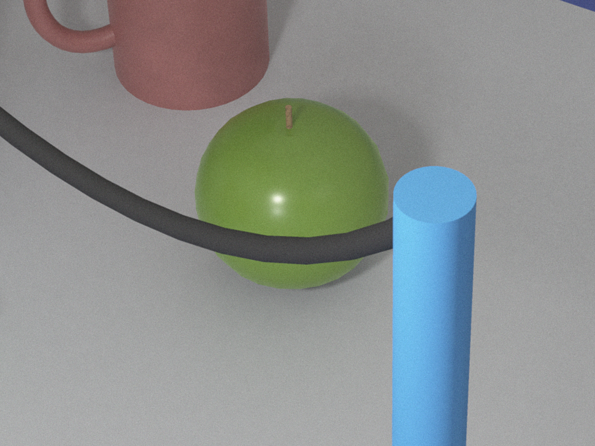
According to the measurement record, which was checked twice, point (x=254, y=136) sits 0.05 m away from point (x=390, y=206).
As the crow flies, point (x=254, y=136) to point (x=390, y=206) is 0.05 m.
